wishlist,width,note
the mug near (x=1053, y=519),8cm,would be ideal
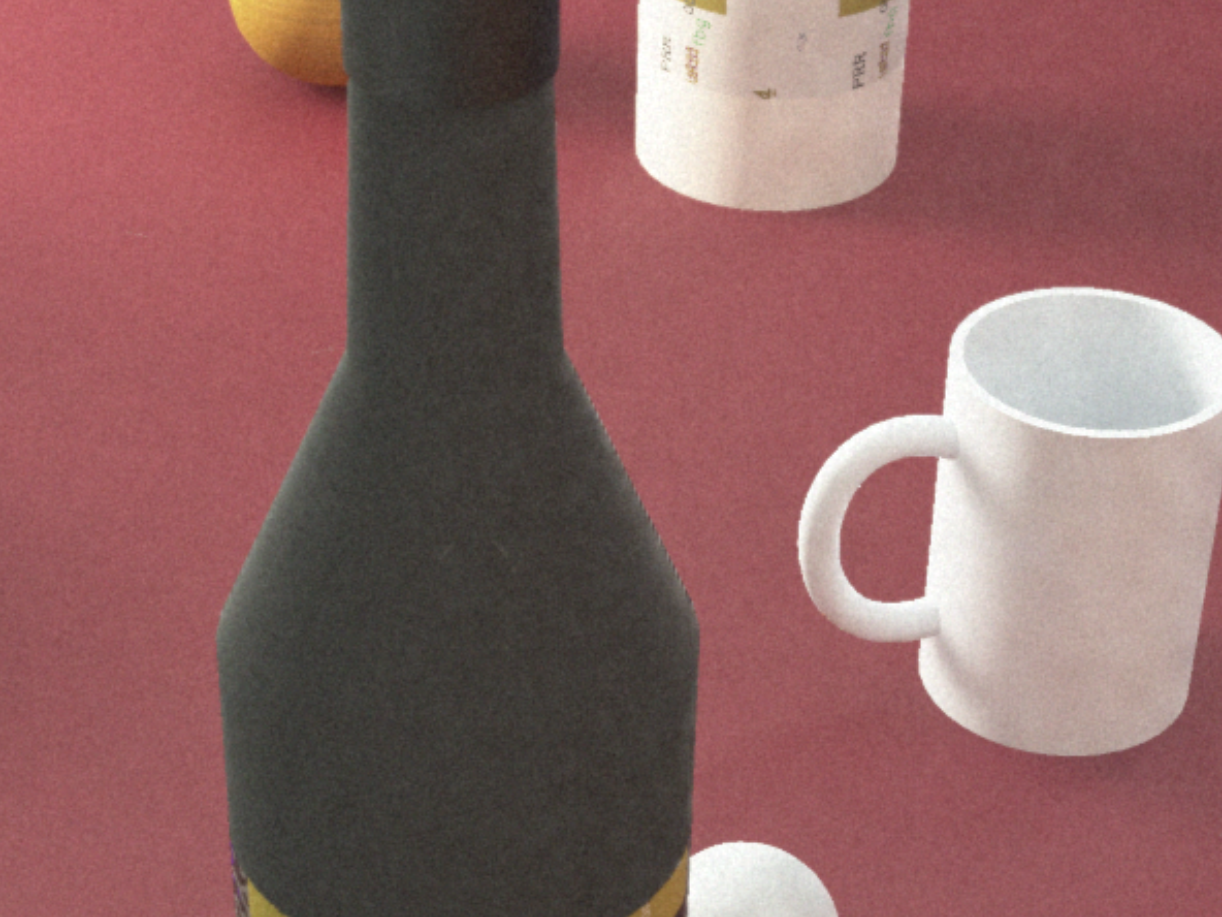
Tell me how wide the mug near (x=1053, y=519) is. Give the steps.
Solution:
Depth ≈ 72.1 cm
Opposite edges: (815, 478), (1212, 544)
Apparent size = √((1212 − 815)² + (544 − 478)²) = 402 px
Focal length ≈ 2990 px
Real size = depth × apparent size / focal length = 72.1 × 402 / 2990 = 9.7 cm
